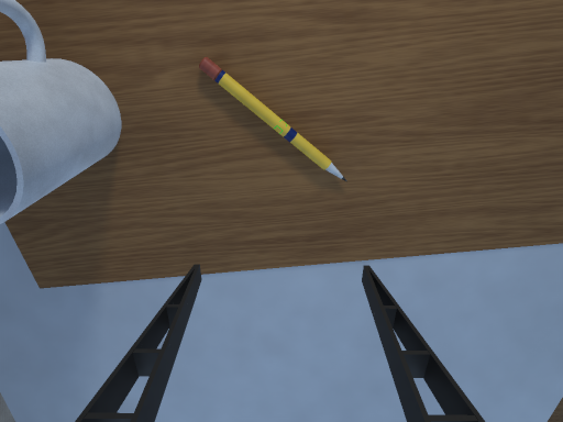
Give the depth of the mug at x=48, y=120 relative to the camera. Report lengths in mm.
~180 mm
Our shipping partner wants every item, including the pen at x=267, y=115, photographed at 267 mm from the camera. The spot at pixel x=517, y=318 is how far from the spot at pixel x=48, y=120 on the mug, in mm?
~458 mm
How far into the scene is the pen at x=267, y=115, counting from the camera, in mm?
~253 mm
